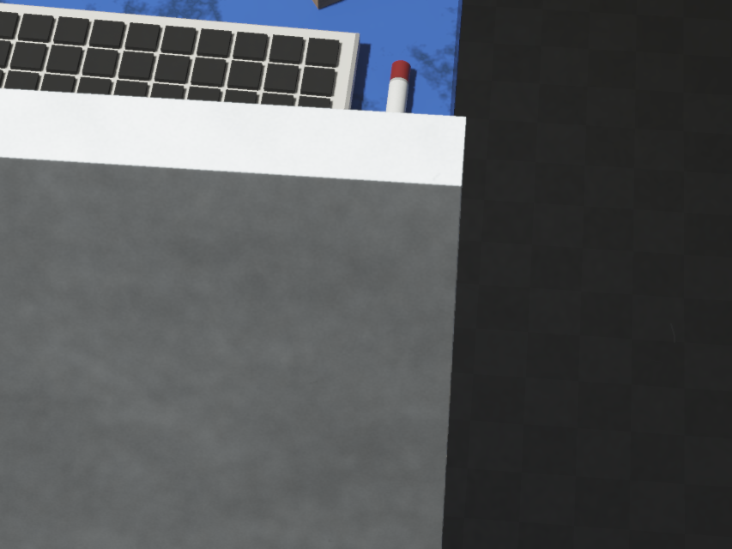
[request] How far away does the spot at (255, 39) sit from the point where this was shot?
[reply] 101 centimetres
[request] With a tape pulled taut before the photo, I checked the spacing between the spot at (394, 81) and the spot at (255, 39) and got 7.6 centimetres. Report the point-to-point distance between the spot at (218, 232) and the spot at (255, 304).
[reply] 3.5 centimetres
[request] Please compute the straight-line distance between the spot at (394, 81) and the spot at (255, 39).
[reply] 7.6 centimetres
